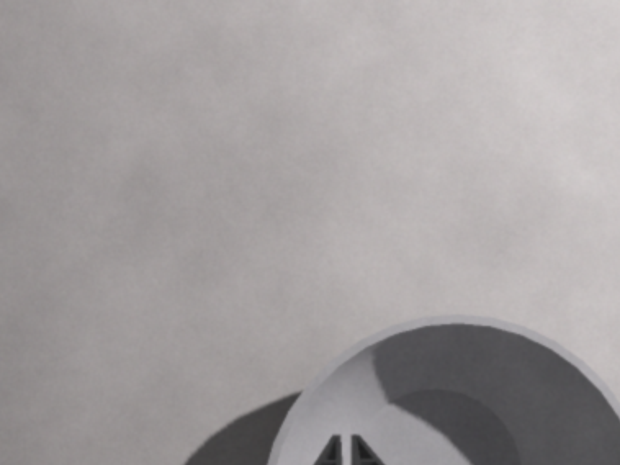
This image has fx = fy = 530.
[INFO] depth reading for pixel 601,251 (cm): 21.7
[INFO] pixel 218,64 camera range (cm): 23.4
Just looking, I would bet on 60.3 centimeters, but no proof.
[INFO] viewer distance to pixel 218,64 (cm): 23.4
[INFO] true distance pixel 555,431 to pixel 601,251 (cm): 7.7
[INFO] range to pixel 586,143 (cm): 22.4
